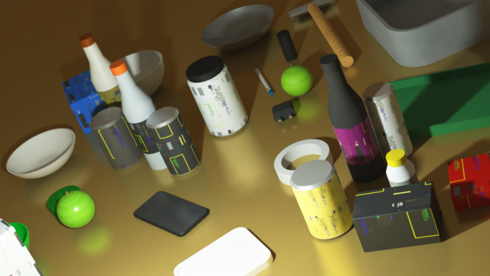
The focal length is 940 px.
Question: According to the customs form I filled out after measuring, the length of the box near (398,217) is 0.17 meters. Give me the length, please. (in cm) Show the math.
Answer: Real span ≈ 17.0 cm, as given
So the length is 17.0 cm.
